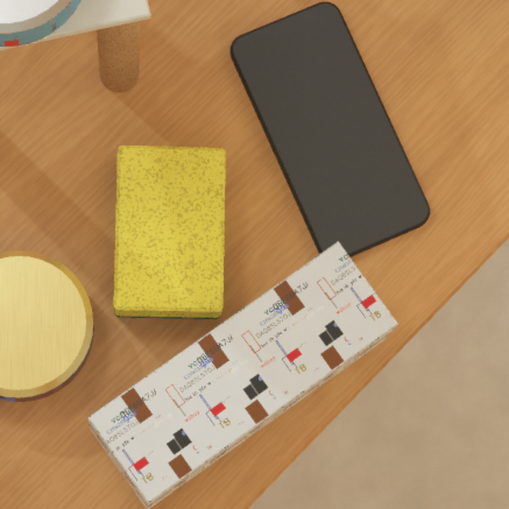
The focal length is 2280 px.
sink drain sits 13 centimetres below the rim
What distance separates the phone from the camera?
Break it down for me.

Real size: about 7.2 cm
Edge pixels: (275, 156), (383, 107)
Apparent size = sqrt((383 - 275)^2 + (156 - 107)^2) = 119 px
Depth = focal length * real size / apparent size = 2280 * 7.2 / 119 = 137.9 cm
